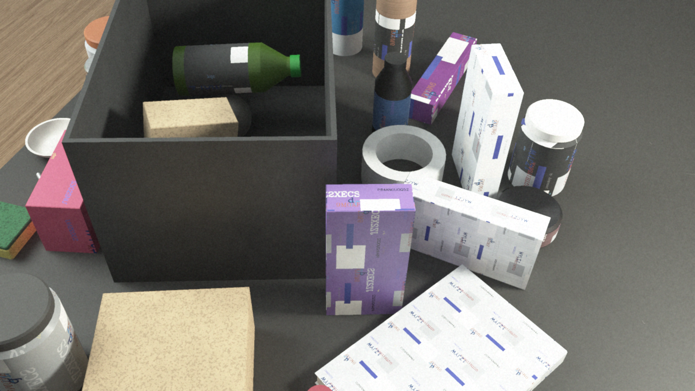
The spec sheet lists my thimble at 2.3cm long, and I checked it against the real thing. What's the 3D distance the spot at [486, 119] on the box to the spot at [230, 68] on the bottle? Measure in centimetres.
It's about 34.5cm.
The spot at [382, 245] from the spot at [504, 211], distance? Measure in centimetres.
~16.6cm
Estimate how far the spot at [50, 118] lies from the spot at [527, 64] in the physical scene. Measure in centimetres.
Somewhere around 180.8cm.
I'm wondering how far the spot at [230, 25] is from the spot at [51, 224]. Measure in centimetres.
Just about 38.1cm.
